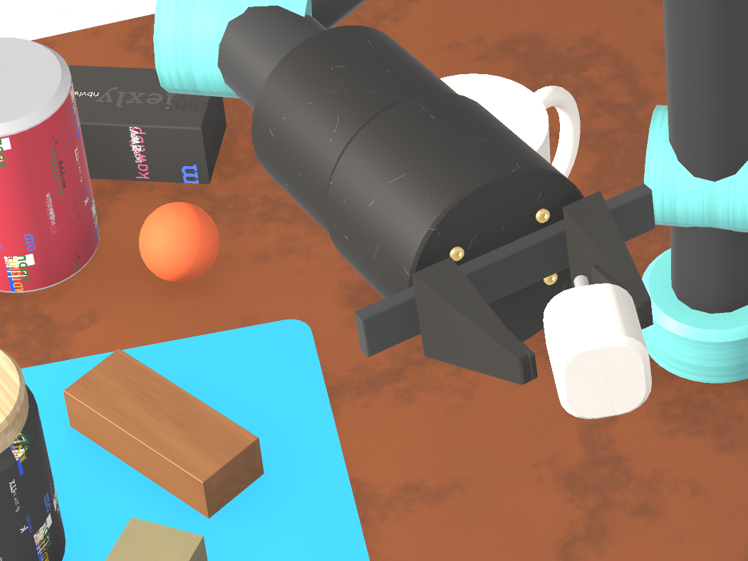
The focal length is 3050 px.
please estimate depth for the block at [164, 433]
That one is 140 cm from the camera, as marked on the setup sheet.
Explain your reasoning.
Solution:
Distance ≈ 140.0 cm (given)
No estimate is needed, so the answer is 140.0 cm.
